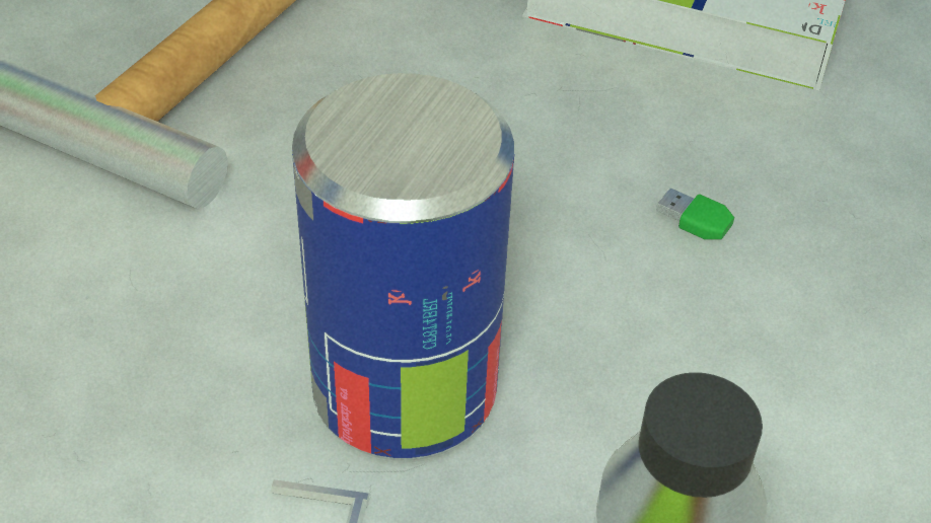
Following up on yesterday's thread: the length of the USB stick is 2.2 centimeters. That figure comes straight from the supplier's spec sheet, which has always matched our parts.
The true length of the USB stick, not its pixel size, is 2.2 centimeters.
